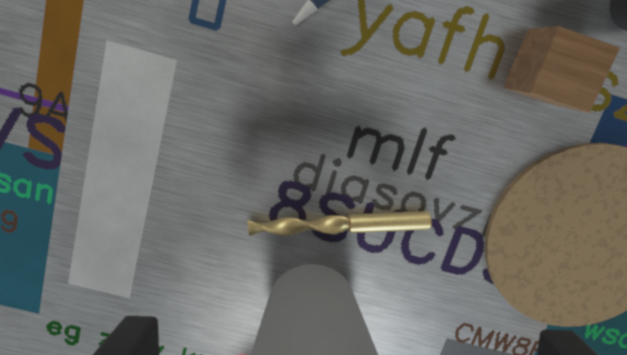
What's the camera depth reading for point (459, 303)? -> Approximately 255 mm.
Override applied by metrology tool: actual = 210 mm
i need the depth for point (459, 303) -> 210 mm.
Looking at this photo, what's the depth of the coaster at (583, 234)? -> Approximately 199 mm.
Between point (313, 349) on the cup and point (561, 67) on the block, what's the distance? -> Approximately 122 mm.
